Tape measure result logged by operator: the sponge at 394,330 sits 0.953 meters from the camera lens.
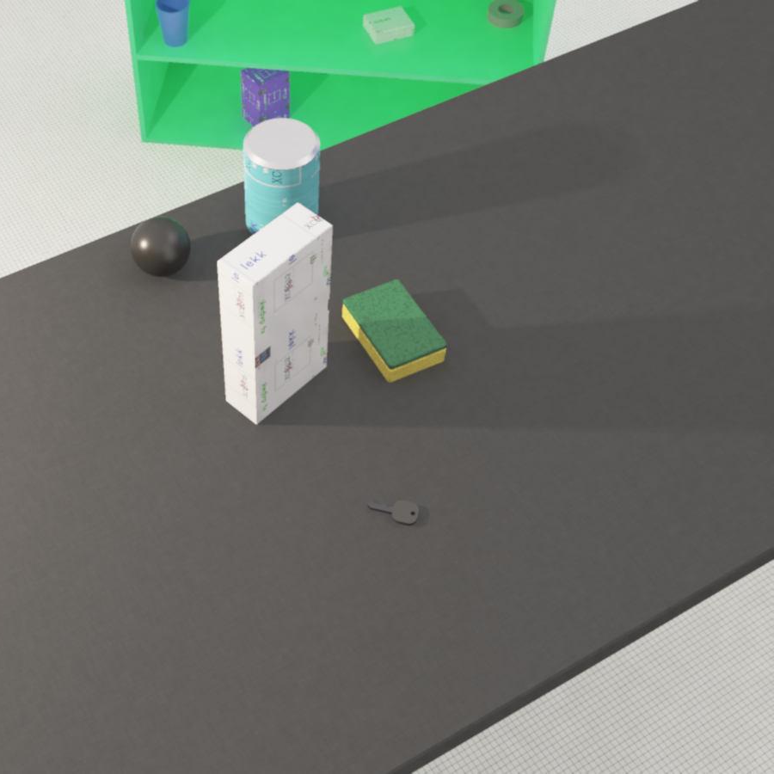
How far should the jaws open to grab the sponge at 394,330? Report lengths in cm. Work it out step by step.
Distance from the camera = 95.3 cm, as given
Edge pixels: (366, 349), (421, 310)
Size in pixels = √((421 − 366)² + (349 − 310)²) = 67 px
Focal length ≈ 1190 px
Physical size = distance from the camera × size in pixels / focal length = 95.3 × 67 / 1190 = 5.4 cm
